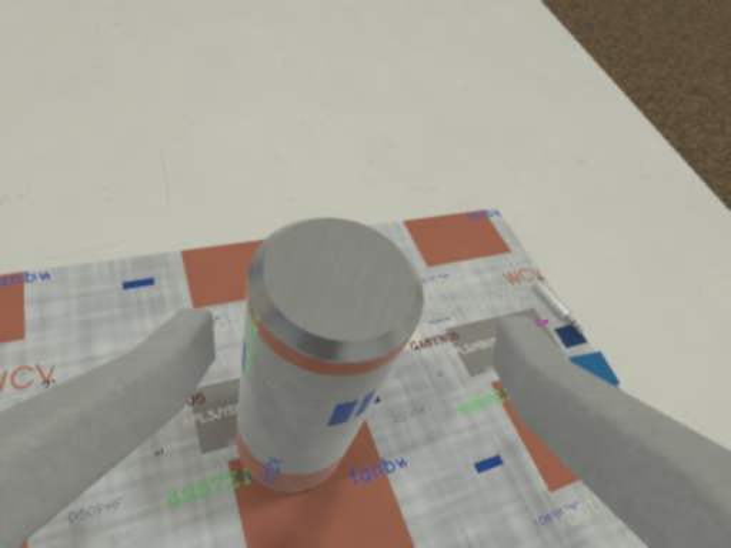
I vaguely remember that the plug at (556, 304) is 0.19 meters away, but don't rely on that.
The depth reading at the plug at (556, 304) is 0.34 meters.
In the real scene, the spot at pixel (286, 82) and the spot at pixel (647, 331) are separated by 0.35 meters, point to point.
